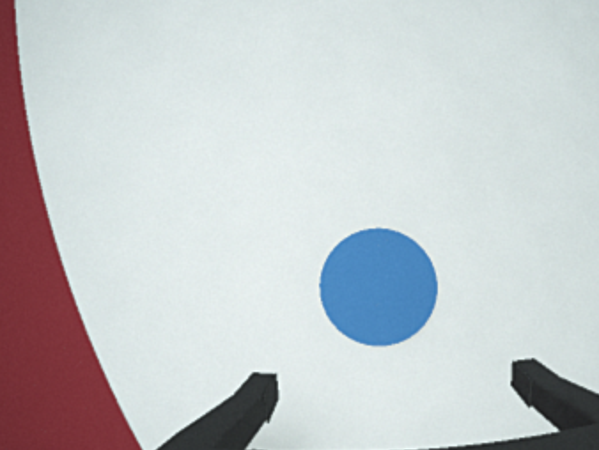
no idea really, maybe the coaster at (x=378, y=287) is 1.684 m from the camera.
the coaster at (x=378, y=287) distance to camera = 0.324 m.
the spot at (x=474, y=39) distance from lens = 0.376 m.
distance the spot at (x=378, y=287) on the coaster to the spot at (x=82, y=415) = 0.977 m.
